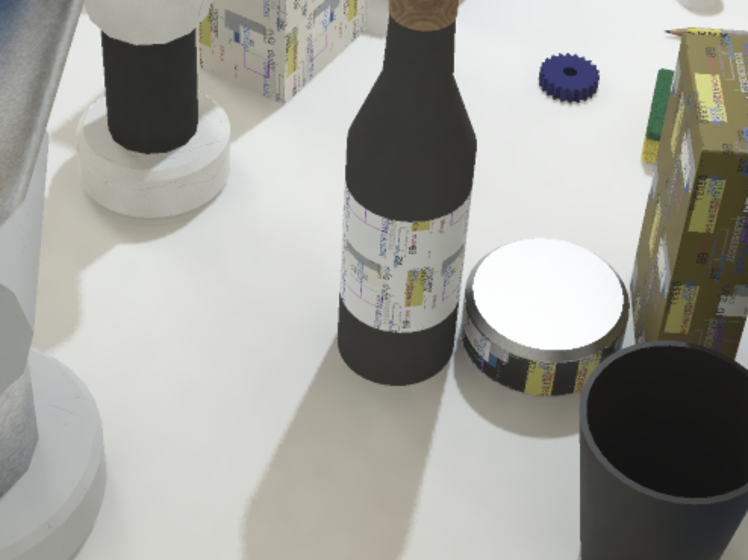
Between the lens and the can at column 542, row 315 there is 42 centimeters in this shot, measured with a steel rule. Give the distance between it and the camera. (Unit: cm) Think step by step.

Distance ≈ 42.0 cm (given)
No estimate is needed, so the answer is 42.0 cm.
